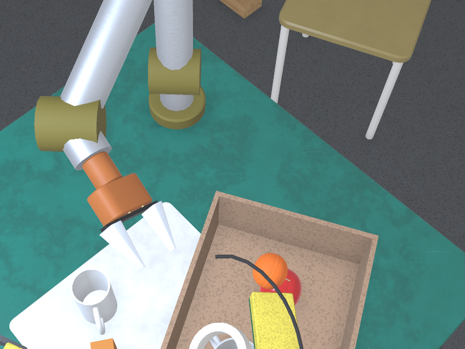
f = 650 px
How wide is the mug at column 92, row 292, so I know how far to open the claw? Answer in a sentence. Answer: The width across the mug at column 92, row 292 works out to 0.063 m.
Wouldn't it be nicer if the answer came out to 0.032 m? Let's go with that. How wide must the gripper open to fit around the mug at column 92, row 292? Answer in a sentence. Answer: Edge to edge, the mug at column 92, row 292 spans 0.063 m.
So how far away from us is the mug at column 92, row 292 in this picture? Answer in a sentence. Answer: The z-distance from the camera to the mug at column 92, row 292 is 1.216 m.
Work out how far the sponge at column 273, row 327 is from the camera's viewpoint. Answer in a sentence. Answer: Relative to the camera, the sponge at column 273, row 327 sits at a depth of 1.075 m.
